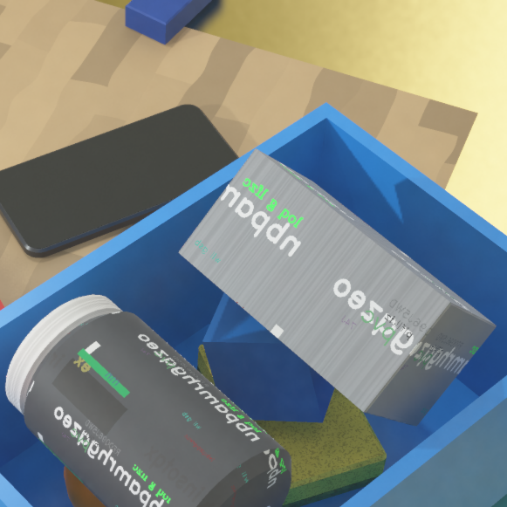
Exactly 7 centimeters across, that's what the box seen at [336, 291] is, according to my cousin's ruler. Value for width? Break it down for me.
Actual span = 7.0 cm (your figure)
So the width is 7.0 cm.
